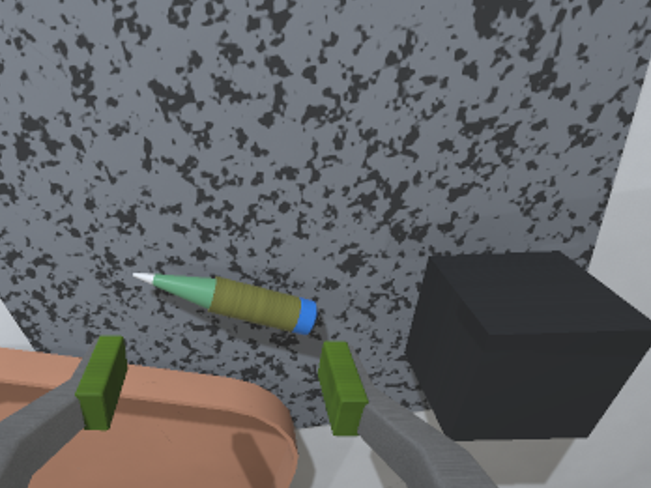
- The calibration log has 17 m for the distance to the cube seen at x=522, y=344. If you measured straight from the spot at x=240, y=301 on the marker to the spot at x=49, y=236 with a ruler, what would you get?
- 9.1 cm
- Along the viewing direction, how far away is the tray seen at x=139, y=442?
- 23.5 cm
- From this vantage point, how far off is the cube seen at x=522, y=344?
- About 16.9 cm, going by the photo. Is 17 m a typo?
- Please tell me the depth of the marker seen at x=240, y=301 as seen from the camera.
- 18.8 cm
